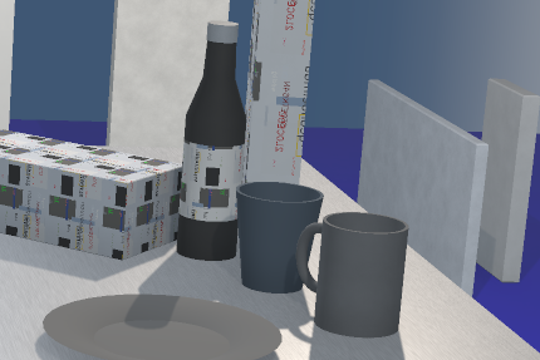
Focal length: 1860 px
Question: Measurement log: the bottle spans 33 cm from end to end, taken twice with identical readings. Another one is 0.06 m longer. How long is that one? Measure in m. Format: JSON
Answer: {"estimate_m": 0.39}

